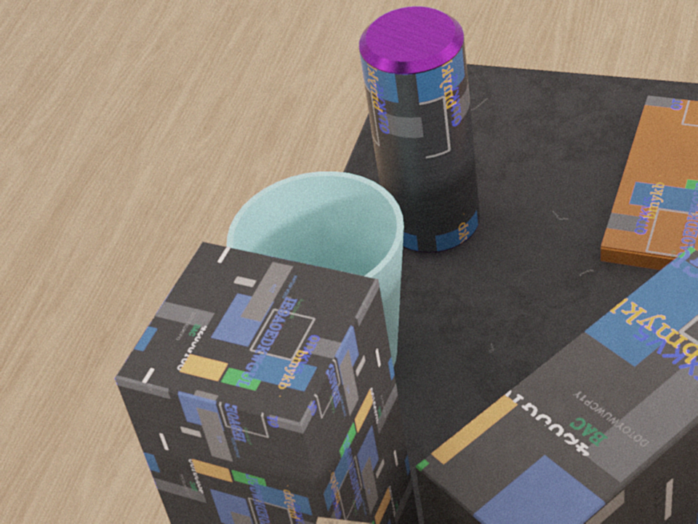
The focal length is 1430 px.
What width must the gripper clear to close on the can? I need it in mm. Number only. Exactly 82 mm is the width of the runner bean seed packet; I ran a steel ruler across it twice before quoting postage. 52
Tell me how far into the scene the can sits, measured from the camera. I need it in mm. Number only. 722
